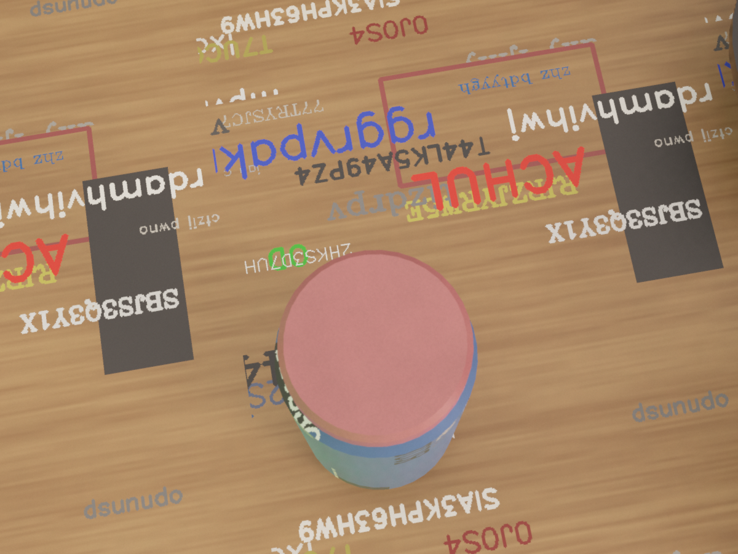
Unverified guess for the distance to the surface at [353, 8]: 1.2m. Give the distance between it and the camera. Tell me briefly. I'd say 0.55m.
